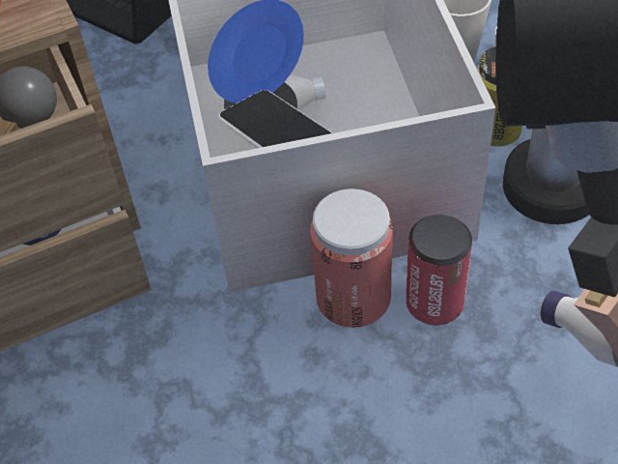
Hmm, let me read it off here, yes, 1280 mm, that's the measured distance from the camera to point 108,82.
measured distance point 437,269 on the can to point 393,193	100 mm
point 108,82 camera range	1280 mm
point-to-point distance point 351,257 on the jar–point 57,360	338 mm
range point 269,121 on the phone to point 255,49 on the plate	145 mm
